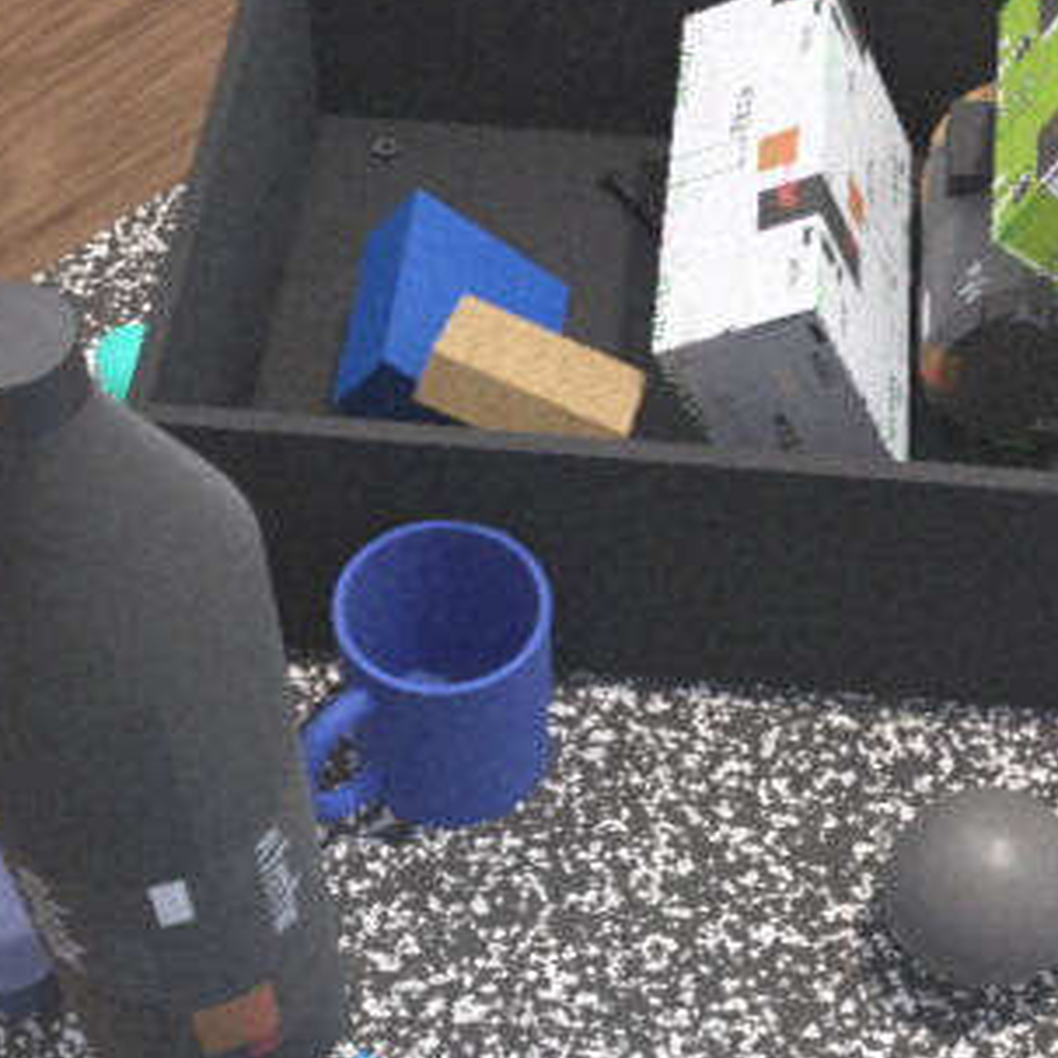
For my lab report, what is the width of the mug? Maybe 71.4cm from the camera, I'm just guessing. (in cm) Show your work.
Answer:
Depth ≈ 66.5 cm
Edge pixels: (343, 673), (549, 673)
Apparent size = 549 - 343 = 206 px
Focal length ≈ 2030 px
Actual size = depth · apparent size / focal length = 66.5 · 206 / 2030 = 6.7 cm
